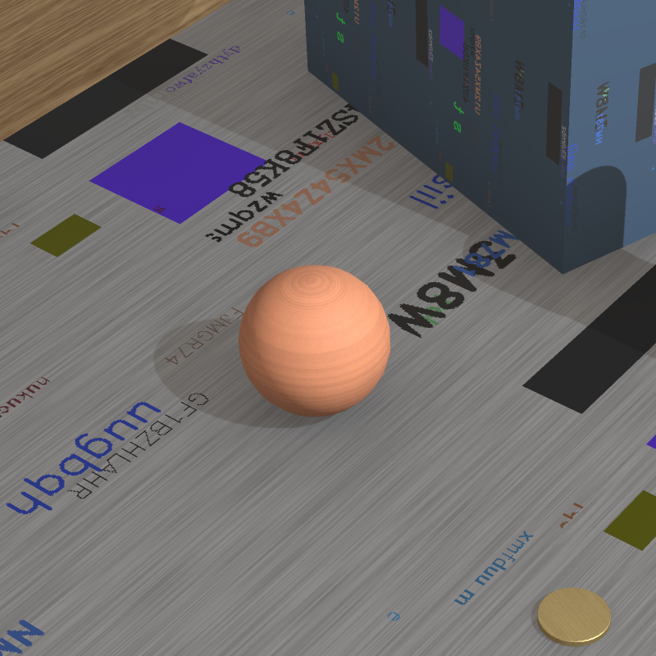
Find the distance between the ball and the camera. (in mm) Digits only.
552

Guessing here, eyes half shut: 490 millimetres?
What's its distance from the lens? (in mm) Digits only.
552

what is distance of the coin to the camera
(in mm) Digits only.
517

